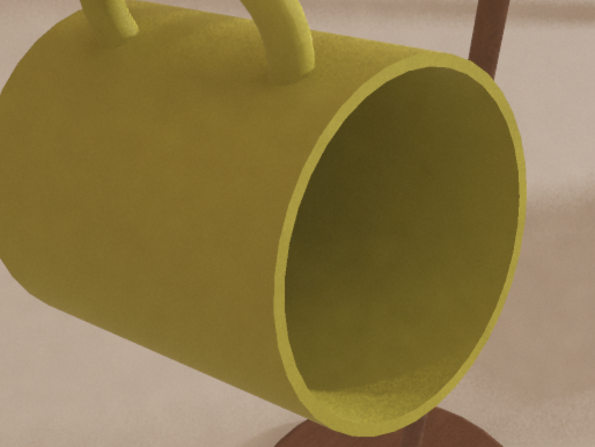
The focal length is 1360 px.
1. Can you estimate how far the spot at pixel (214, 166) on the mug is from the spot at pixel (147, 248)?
26mm
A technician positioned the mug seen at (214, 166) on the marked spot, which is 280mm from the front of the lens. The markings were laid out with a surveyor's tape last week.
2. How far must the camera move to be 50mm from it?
230mm
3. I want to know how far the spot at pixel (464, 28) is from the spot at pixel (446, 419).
322mm
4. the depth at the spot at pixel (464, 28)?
946mm
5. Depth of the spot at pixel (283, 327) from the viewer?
271mm
